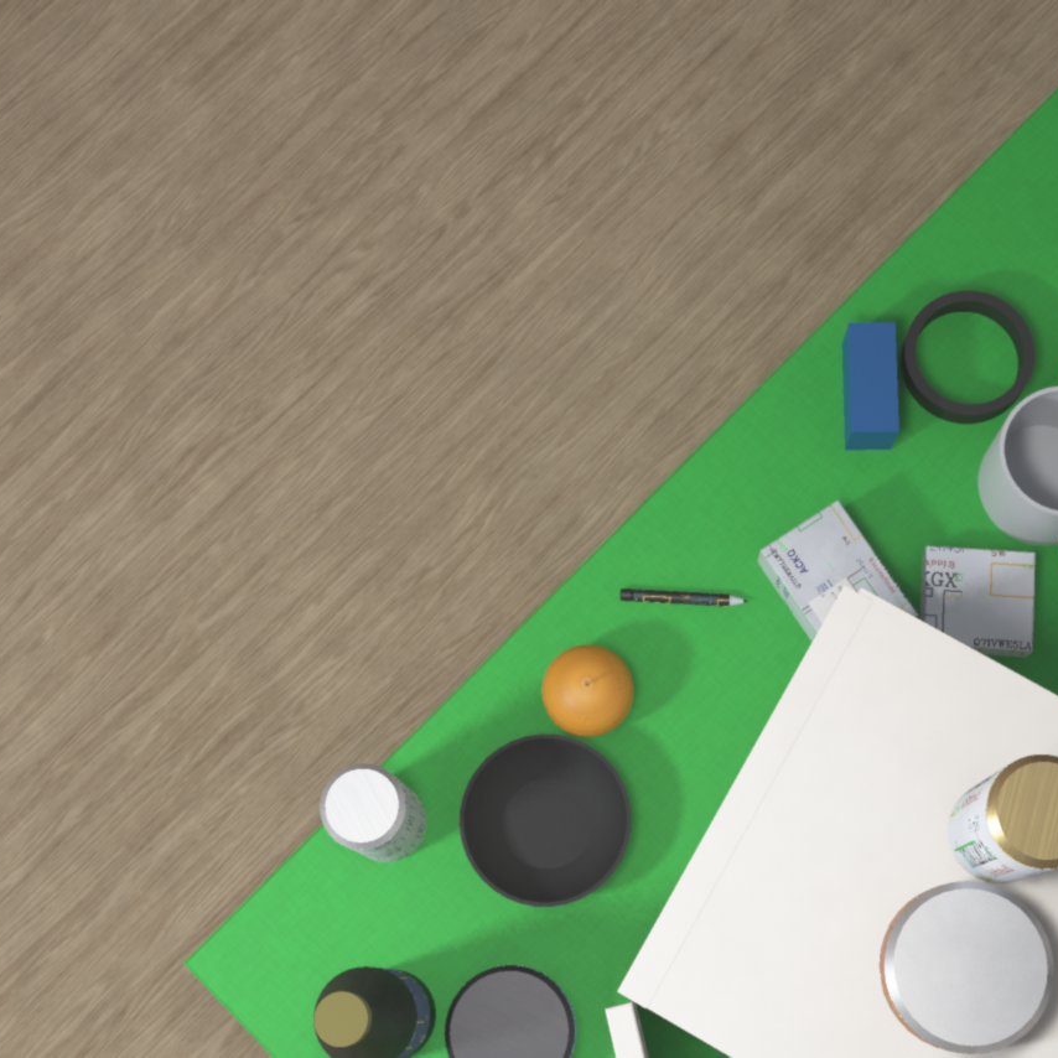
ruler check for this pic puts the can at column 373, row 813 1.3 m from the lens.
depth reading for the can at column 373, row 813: 1.3 m.
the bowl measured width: 0.1 m.
